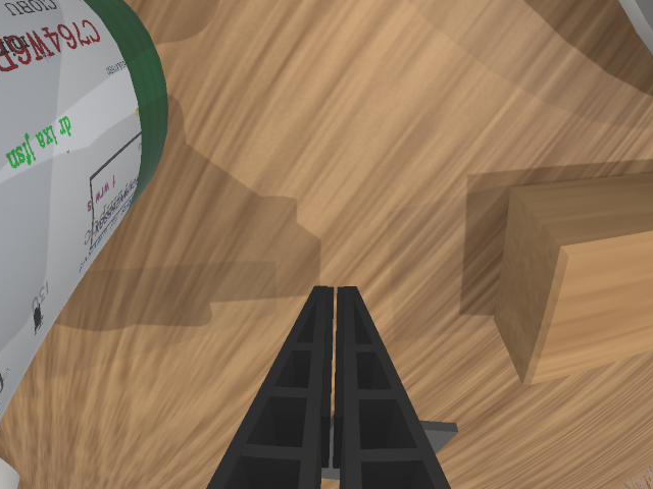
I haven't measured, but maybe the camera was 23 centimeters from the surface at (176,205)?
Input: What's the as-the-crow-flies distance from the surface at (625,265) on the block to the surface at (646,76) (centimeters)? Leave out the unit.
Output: 4.7
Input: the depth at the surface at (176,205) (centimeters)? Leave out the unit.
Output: 8.8
